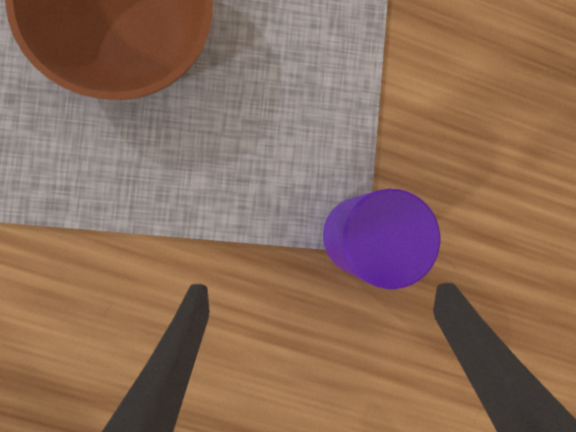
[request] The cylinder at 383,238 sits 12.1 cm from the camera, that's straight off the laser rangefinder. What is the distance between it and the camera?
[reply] 12.1 cm
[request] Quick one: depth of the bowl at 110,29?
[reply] approximately 15 cm
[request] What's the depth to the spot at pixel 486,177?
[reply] approximately 16.7 cm
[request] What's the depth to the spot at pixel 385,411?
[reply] approximately 16.1 cm
